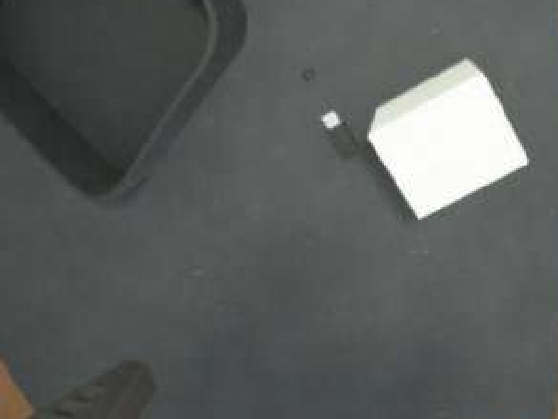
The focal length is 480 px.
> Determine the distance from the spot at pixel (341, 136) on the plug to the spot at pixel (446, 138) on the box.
12.3 cm
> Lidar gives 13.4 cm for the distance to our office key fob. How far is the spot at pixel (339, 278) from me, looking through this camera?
48.9 cm
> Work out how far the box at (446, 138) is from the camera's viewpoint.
31.1 cm
